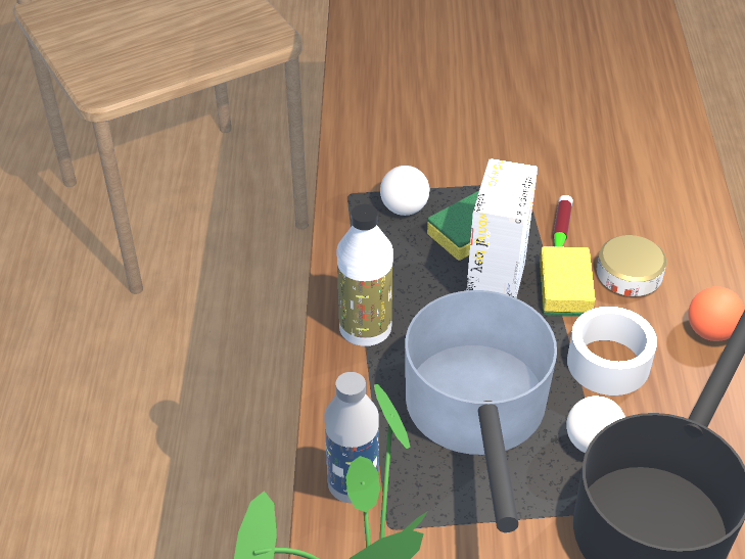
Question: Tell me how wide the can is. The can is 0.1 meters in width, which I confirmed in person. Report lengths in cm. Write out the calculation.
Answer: Actual size = 10.0 cm (from the question)
No estimate is needed, so the answer is 10.0 cm.
